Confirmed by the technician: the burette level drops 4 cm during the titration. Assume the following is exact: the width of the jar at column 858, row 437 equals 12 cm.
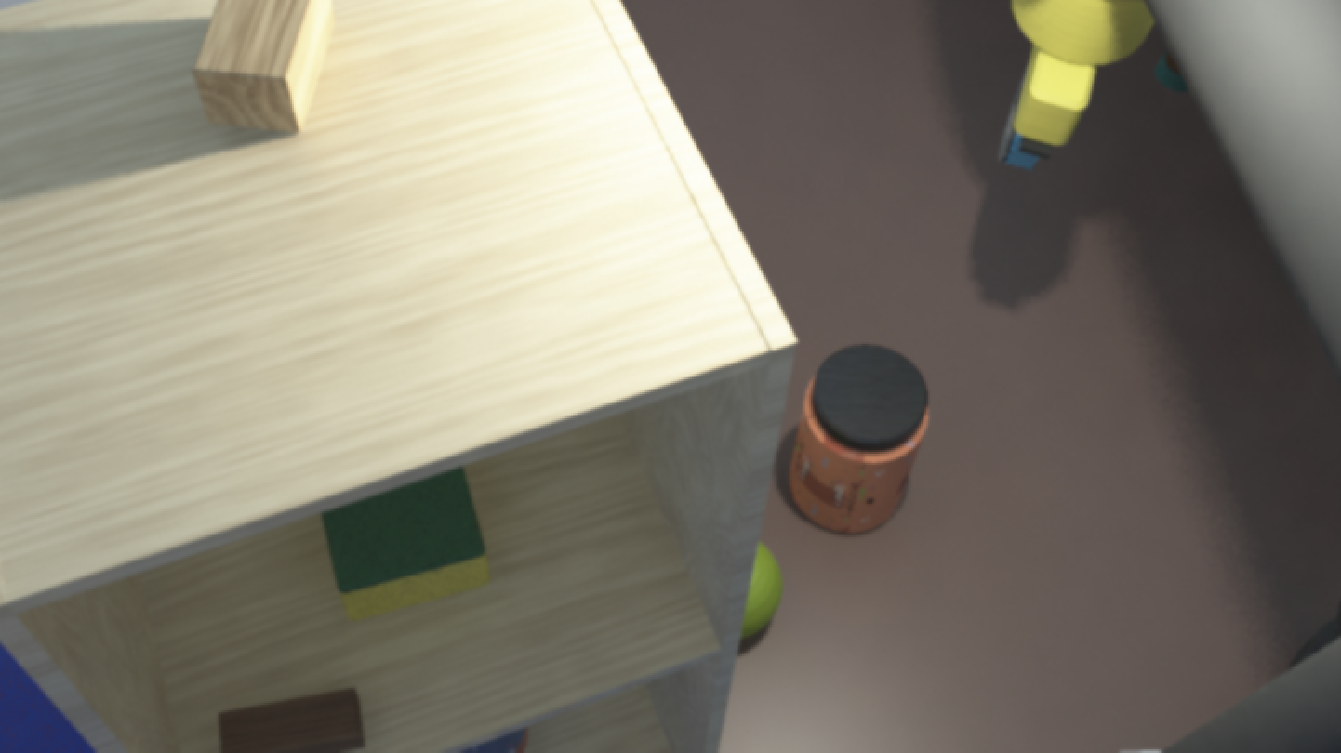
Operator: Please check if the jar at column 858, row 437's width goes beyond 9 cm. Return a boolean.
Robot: True
